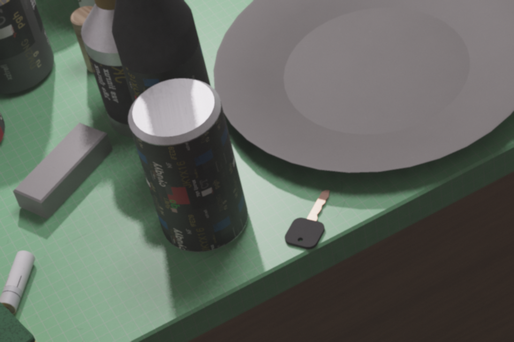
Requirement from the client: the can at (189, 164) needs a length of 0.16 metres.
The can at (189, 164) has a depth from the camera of 0.982 metres.
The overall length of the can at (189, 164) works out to 0.132 metres.
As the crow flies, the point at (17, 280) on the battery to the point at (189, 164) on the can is 0.168 metres.
